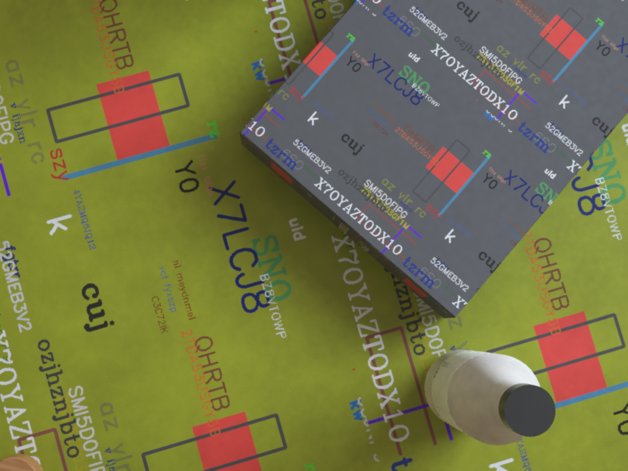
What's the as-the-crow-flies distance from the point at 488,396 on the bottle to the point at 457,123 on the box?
9.1 inches

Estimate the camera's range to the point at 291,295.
34.2 inches

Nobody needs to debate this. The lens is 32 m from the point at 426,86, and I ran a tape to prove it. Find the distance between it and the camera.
That 32 m doesn't fit this picture. I'd estimate 32.5 inches.

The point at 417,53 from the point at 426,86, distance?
1 inch

